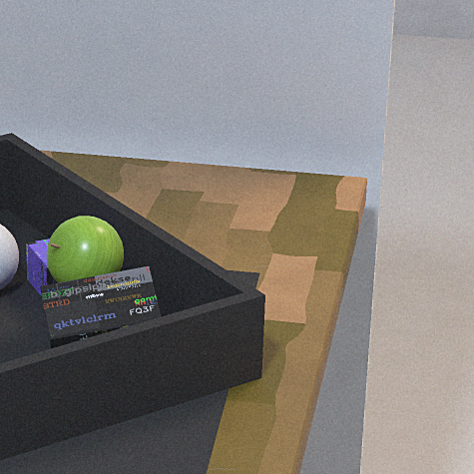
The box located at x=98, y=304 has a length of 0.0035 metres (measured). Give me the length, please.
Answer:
Roughly 0.09 metres. The 0.0035 metres figure must have the wrong number or unit.
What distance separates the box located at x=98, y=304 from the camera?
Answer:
1.57 metres
